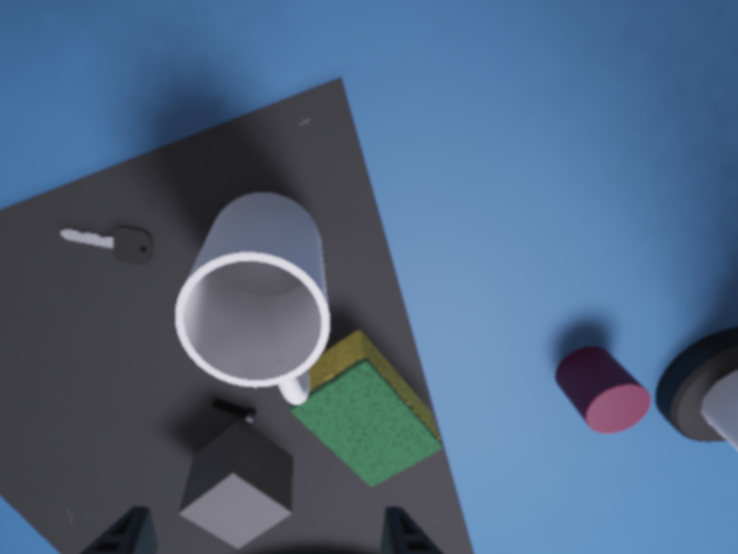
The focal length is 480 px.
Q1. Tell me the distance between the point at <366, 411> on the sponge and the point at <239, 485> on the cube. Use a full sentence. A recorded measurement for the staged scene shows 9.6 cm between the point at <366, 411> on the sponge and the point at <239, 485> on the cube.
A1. Measured point to point, the point at <366, 411> on the sponge and the point at <239, 485> on the cube are 9.6 cm apart.

